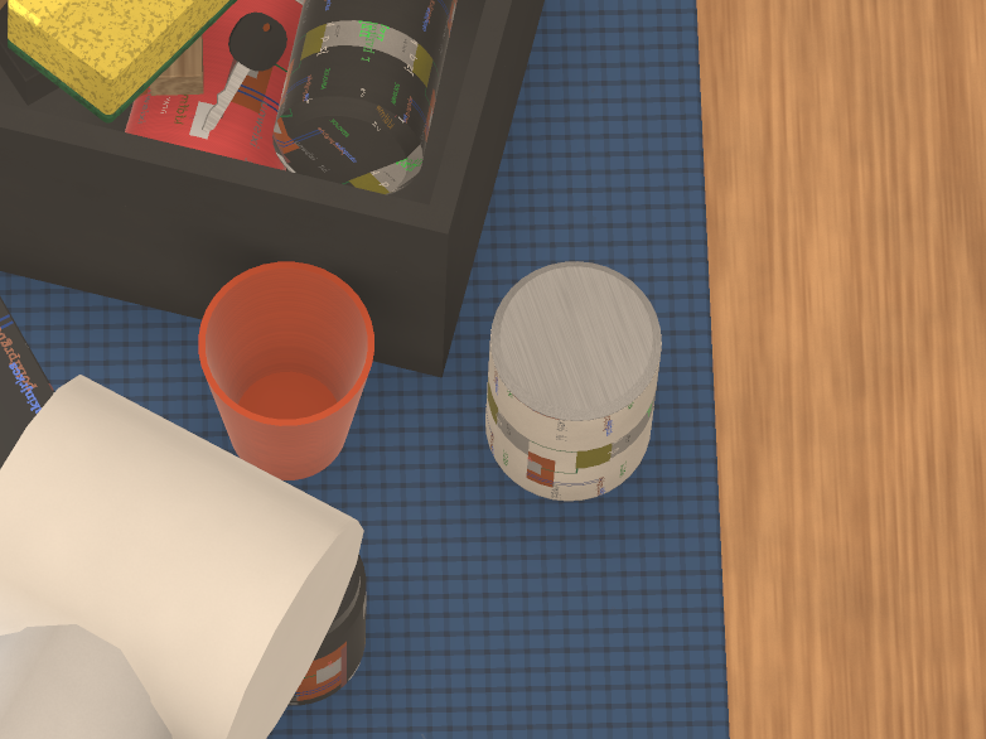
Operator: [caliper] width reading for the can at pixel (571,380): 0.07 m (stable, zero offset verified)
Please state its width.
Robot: 0.07 m
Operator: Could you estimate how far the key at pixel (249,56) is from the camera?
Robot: approx. 2.77 m
